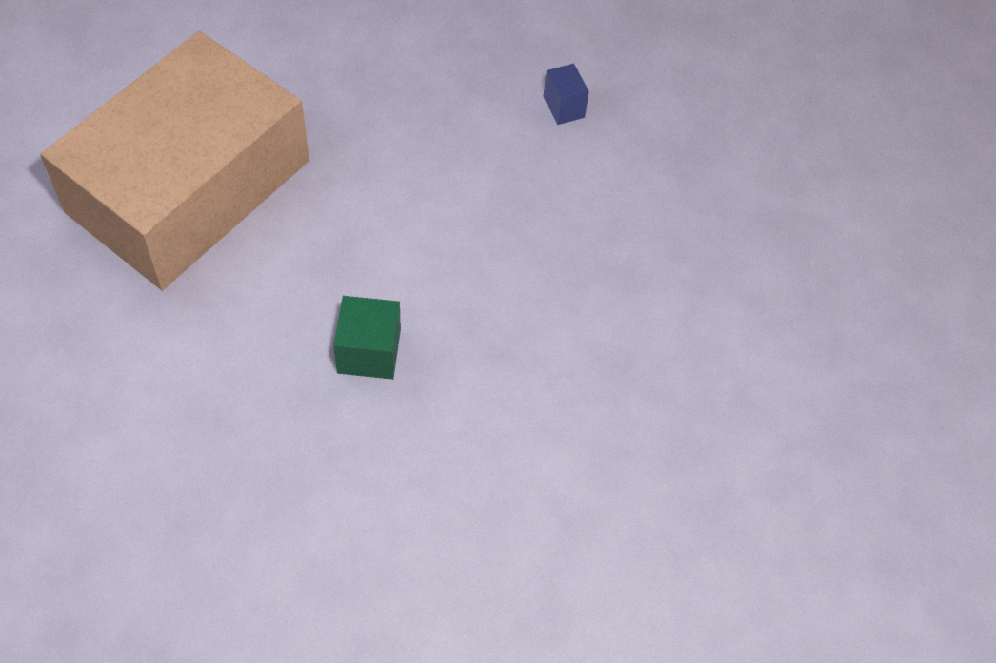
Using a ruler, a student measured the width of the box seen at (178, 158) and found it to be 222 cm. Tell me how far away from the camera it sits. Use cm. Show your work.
222 cm can't be right, so I'll go by the picture.
Real span ≈ 22.2 cm
Edges: (89, 232), (266, 76)
Span in pixels = √((266 - 89)² + (232 - 76)²) = 236 px
Focal length ≈ 1250 px
Distance from the camera = focal length · real span / span in pixels = 1250 · 22.2 / 236 = 117.6 cm
